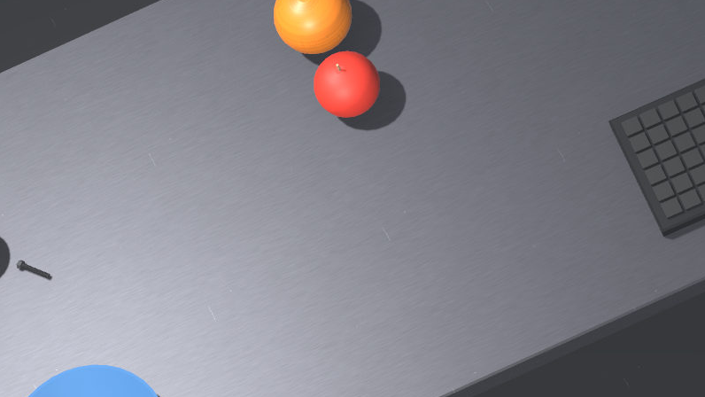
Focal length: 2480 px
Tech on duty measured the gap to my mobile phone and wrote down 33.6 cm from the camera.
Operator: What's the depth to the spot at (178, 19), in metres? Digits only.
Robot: 2.53
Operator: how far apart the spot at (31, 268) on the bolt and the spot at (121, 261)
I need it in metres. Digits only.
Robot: 0.09
